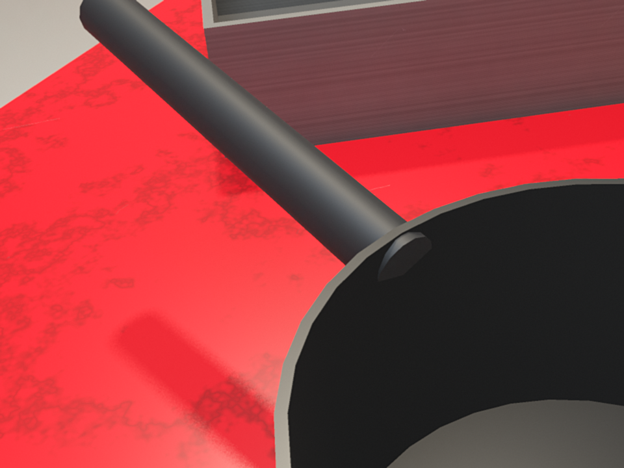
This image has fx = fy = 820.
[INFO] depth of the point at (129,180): 0.438 m
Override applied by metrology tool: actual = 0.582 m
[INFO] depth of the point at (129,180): 0.582 m
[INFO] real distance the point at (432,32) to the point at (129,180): 0.234 m
